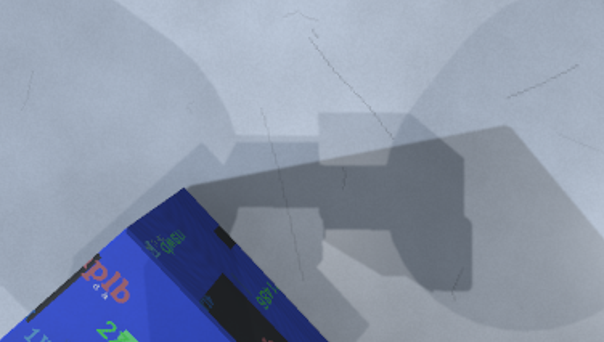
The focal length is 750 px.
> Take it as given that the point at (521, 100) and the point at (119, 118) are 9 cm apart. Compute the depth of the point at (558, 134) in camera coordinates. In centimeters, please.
Depth: 16 cm.
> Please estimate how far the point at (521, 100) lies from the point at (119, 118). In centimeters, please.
Using the given value, 9 cm.
